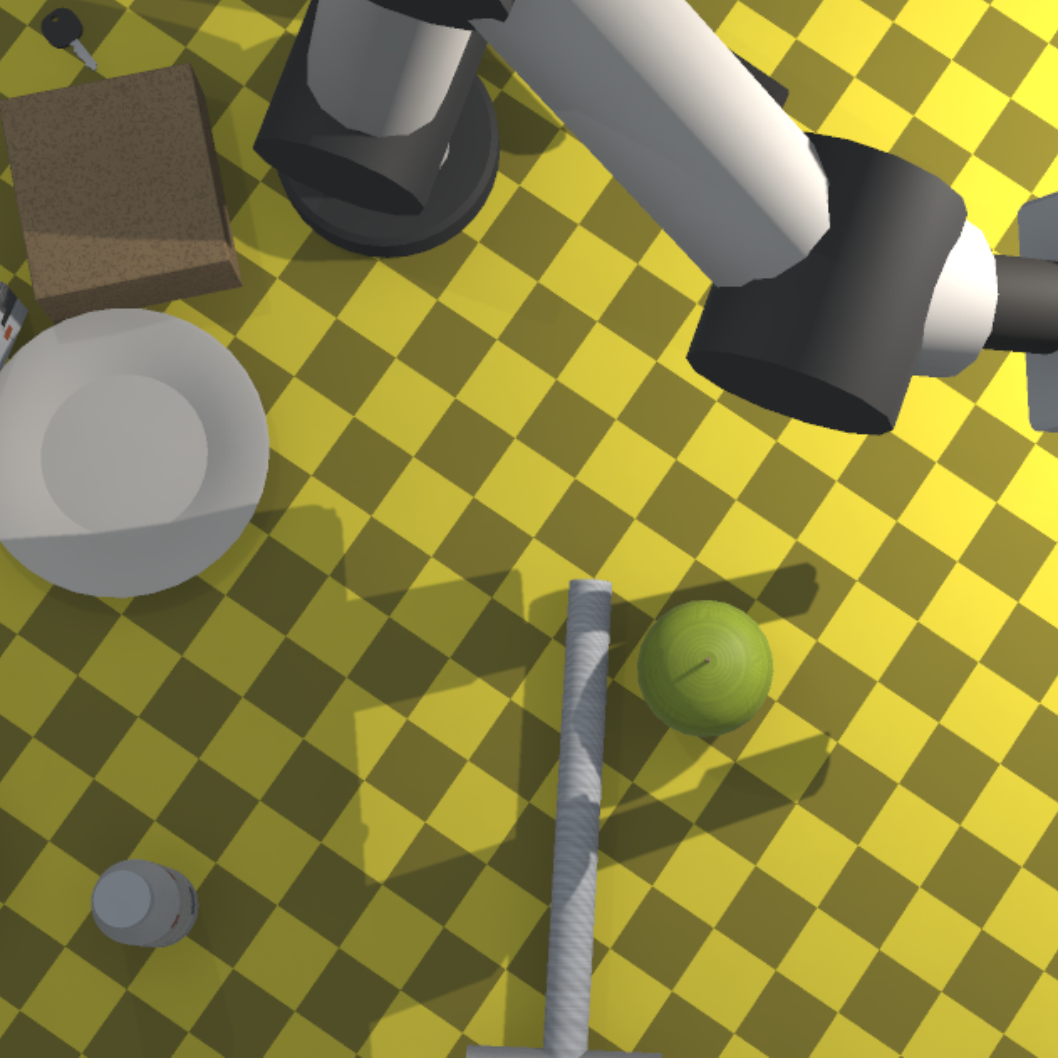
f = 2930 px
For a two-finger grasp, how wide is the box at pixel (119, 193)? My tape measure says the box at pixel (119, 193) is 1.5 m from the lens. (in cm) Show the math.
Depth = 150.0 cm (from the question)
Edge pixels: (19, 214), (218, 174)
Size in the image = √((218 - 19)² + (214 - 174)²) = 203 px
Actual size = depth × size in the image / focal length = 150.0 × 203 / 2930 = 10.4 cm
